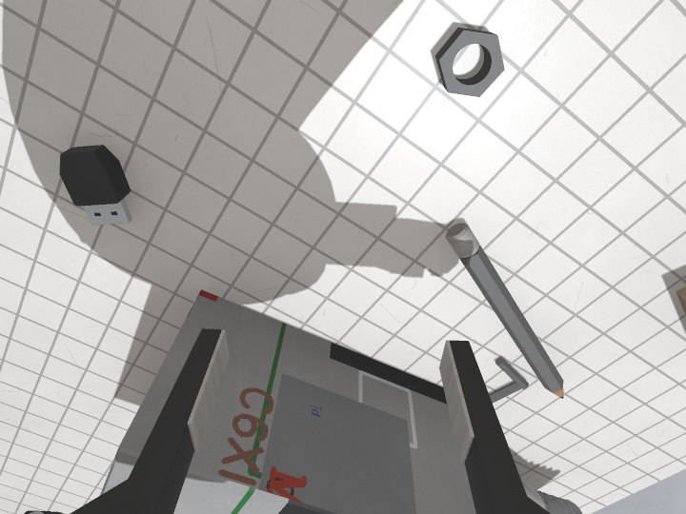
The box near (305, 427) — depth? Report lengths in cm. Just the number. 14.8
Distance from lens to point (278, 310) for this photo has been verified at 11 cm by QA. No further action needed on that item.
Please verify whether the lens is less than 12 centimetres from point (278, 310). yes
